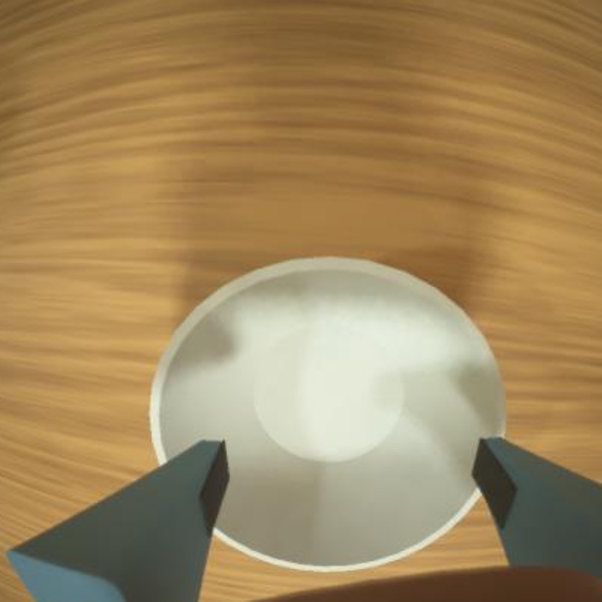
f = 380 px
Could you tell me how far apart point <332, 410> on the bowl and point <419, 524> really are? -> Around 5.3 centimetres.
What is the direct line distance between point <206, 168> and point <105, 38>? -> Roughly 8.1 centimetres in a straight line.
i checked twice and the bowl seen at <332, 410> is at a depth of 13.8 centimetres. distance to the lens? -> The depth is 13.8 centimetres.
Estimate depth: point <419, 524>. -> It's 11.2 centimetres away.
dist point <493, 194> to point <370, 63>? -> I get 6.4 centimetres.
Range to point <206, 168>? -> 13 centimetres.
